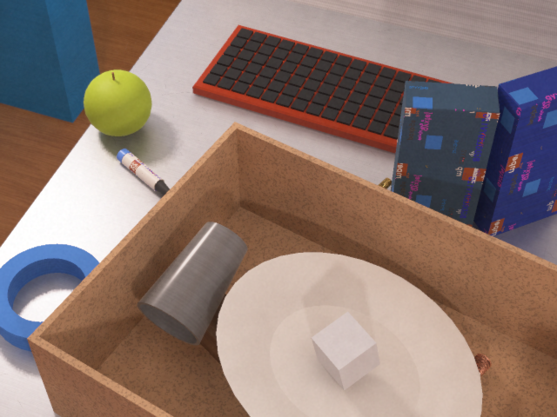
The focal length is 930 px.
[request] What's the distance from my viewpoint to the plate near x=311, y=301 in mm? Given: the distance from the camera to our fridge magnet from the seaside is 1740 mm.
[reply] About 850 mm
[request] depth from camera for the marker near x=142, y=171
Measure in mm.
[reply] About 1020 mm
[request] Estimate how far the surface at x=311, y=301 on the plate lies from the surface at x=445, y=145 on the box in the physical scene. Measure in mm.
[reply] About 193 mm
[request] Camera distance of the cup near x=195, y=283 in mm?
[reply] About 814 mm
